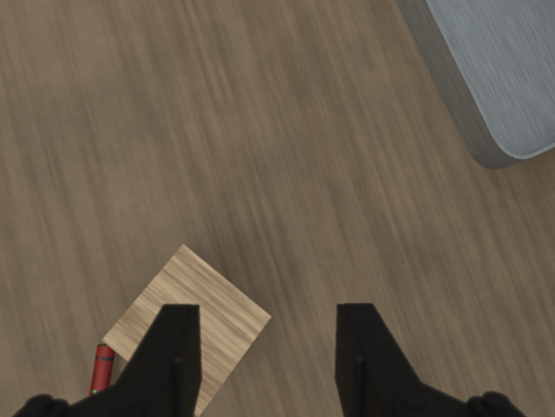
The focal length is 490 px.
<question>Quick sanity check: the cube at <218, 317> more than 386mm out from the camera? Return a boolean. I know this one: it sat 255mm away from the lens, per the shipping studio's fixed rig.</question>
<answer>False</answer>
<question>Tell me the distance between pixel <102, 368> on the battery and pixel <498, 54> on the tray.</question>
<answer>I get 390mm.</answer>
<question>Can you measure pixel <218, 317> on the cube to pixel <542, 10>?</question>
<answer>Straight line: 406mm.</answer>
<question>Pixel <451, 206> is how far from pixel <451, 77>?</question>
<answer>I get 100mm.</answer>
